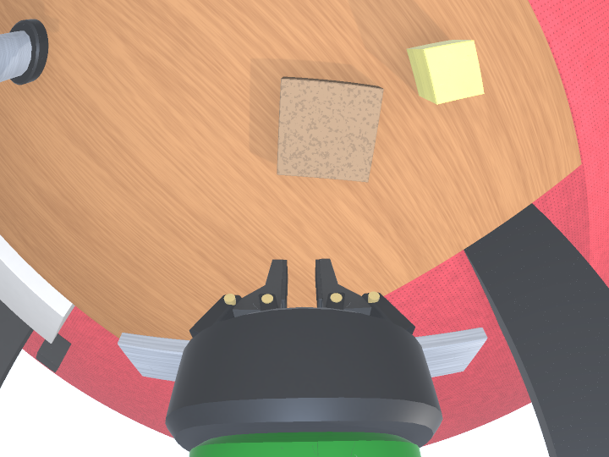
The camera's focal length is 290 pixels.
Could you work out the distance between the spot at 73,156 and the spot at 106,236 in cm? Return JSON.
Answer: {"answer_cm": 13}
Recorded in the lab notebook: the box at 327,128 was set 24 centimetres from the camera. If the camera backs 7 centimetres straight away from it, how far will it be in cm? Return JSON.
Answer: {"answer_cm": 31}
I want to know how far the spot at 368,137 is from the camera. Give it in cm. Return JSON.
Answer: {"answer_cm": 24}
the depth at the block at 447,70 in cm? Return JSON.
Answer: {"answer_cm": 18}
